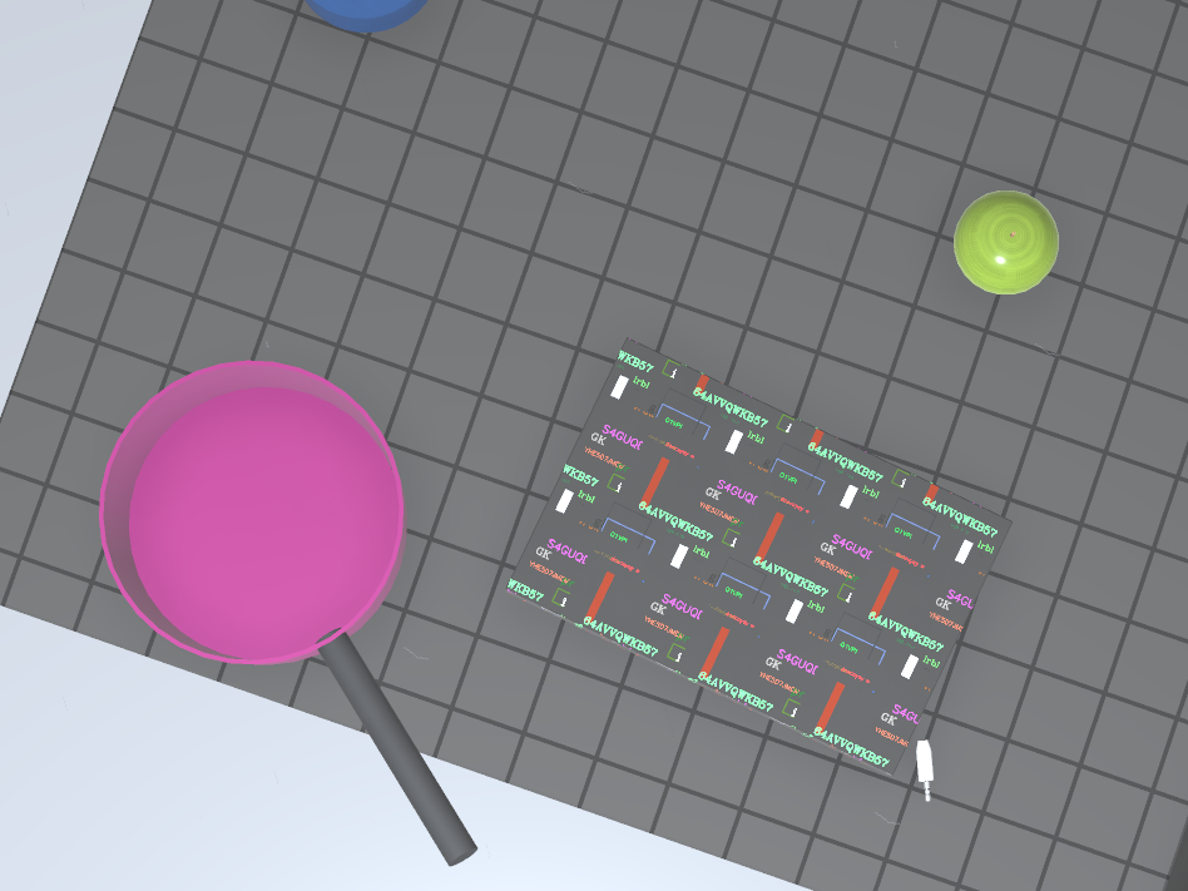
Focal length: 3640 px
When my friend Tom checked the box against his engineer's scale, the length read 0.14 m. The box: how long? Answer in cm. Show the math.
Physical size = 14.0 cm (as stated)
There's nothing to calculate: the length is 14.0 cm.
